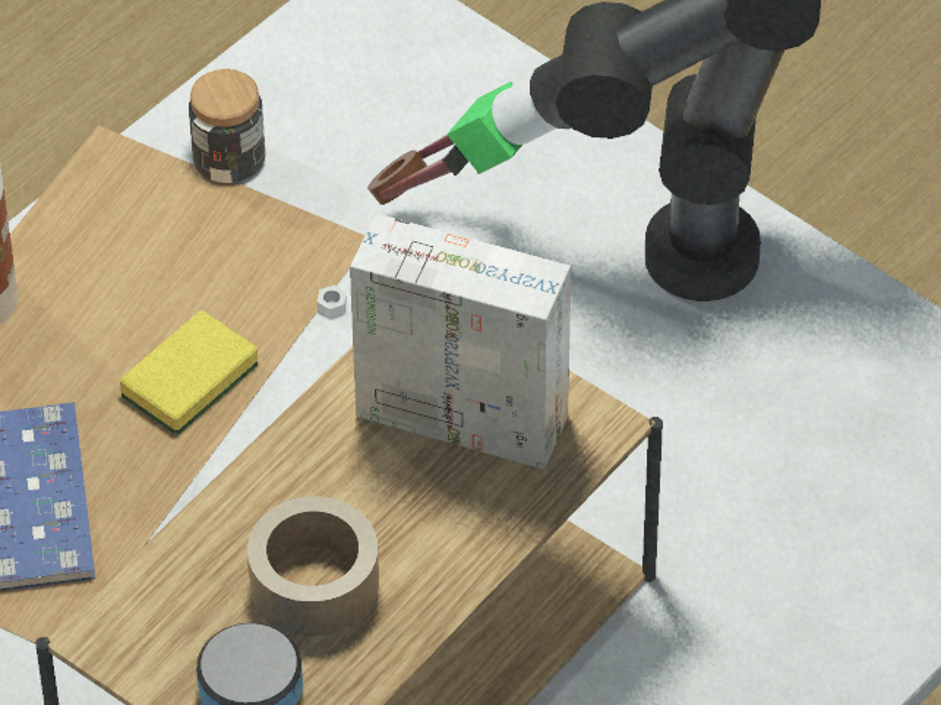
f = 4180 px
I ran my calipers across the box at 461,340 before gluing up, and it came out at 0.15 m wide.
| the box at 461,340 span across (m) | 0.15 |
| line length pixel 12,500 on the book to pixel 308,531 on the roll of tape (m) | 0.33 |
